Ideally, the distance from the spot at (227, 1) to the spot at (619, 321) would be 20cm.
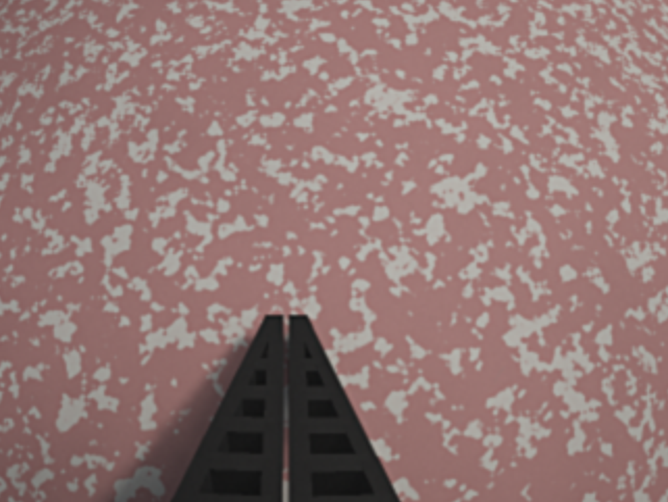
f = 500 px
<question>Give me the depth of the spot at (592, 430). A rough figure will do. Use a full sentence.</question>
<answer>Seen from the camera, the spot at (592, 430) lies at a depth of 10cm.</answer>
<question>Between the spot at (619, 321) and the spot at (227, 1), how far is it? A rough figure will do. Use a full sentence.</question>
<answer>Measured point to point, the spot at (227, 1) and the spot at (619, 321) are 15cm apart.</answer>
